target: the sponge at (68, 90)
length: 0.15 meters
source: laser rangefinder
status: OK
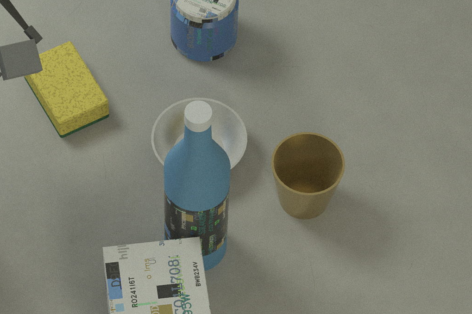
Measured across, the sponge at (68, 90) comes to 0.1 meters.
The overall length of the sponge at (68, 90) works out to 0.15 meters.
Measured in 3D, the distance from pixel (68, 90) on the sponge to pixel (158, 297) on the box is 0.46 meters.
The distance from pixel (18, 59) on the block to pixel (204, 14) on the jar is 0.43 meters.
